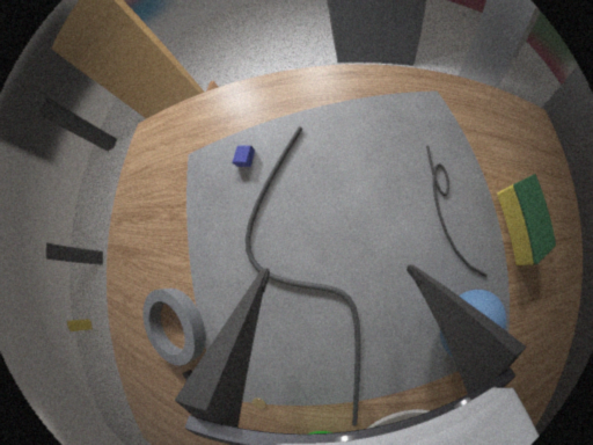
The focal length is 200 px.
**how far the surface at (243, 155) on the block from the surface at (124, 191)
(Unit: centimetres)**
30.6 centimetres

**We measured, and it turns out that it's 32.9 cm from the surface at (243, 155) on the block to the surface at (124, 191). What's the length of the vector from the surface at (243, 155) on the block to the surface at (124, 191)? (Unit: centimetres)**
32.9 centimetres

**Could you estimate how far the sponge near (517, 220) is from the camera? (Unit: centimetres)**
14 centimetres

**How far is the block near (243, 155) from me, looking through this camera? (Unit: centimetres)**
24.2 centimetres

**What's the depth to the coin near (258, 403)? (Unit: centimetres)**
19 centimetres

